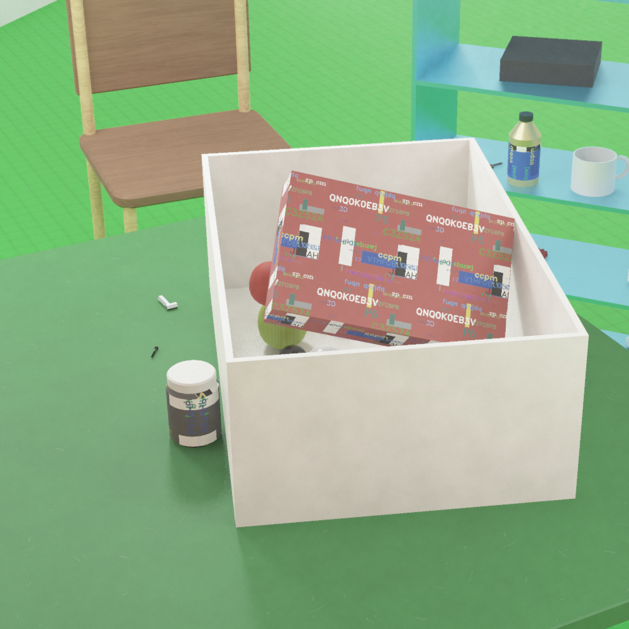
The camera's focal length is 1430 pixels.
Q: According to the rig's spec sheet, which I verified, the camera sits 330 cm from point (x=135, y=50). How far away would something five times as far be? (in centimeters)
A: That comes to 1650 cm.
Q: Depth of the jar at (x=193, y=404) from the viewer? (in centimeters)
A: The depth is 176 cm.
